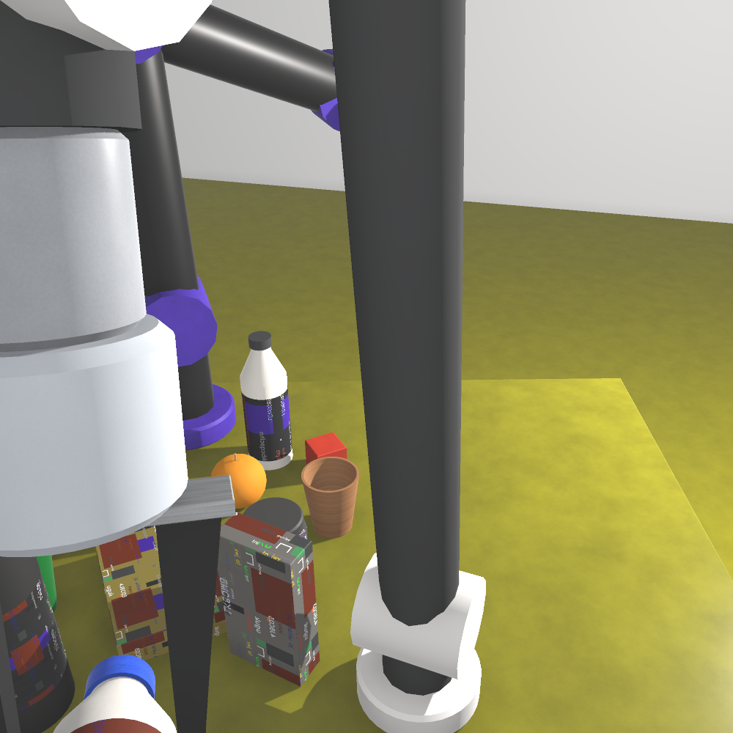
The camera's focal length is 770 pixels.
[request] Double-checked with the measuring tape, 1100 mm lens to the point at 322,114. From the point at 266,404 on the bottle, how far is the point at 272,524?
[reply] 248 mm
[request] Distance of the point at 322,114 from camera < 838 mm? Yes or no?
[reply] no
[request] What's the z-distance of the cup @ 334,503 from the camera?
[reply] 885 mm
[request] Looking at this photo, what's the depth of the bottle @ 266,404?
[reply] 985 mm
